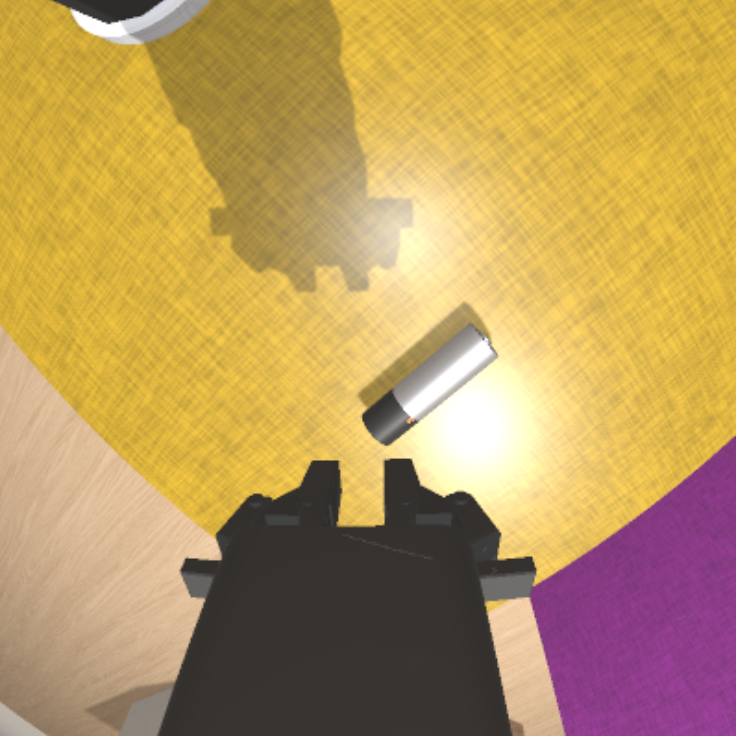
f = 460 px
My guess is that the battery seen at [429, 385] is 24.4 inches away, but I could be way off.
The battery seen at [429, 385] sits 8.2 inches from the camera.
